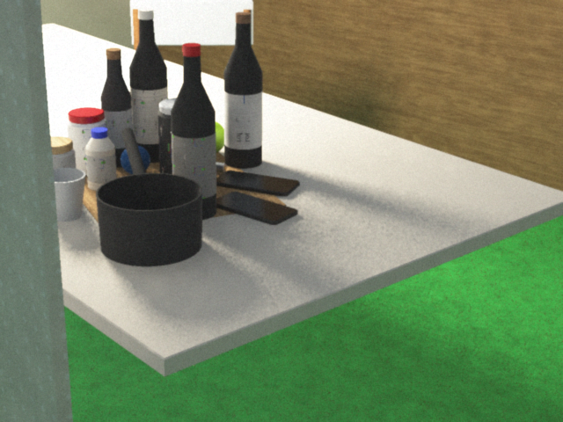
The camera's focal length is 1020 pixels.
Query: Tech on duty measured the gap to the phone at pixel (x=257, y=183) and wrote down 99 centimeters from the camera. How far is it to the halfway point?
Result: That comes to 49.5 centimeters.
